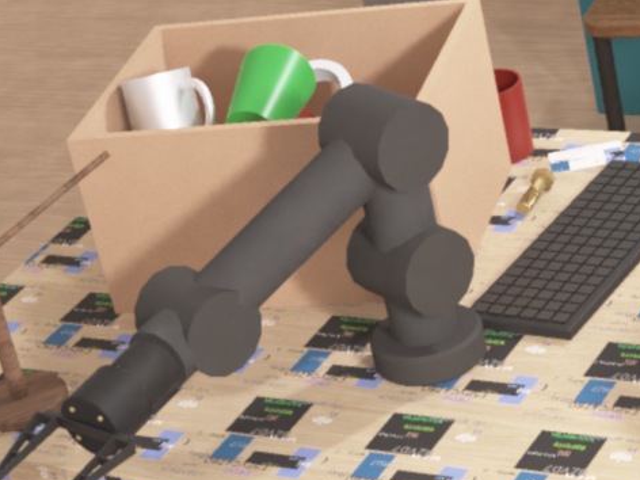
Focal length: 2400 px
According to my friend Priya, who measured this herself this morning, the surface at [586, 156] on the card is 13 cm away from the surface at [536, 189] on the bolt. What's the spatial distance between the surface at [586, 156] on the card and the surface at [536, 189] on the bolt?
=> 13 cm
